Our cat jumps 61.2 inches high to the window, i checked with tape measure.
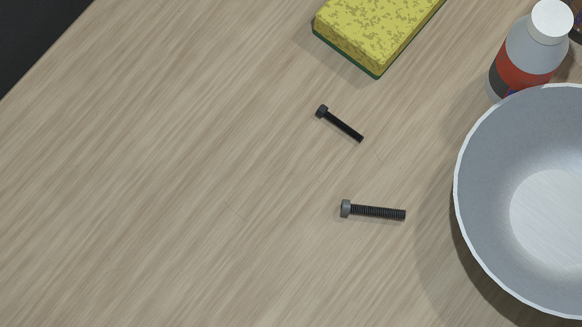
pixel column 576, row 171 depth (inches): 36.6
